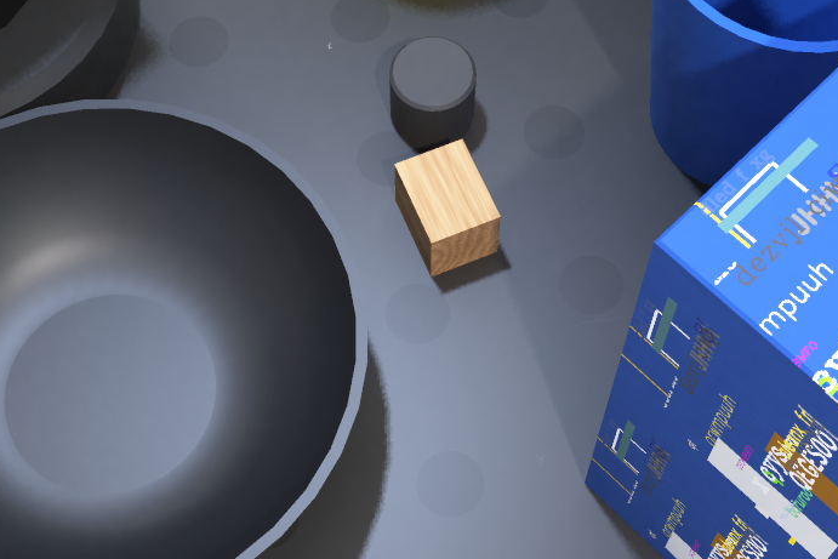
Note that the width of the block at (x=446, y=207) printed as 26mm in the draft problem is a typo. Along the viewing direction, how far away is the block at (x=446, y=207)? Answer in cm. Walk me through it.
True size ≈ 2.4 cm
Endpoints: (408, 225), (485, 189)
Apparent size = √((485 − 408)² + (225 − 189)²) = 85 px
Focal length ≈ 1710 px
Depth = focal length × true size / apparent size = 1710 × 2.4 / 85 = 48.3 cm
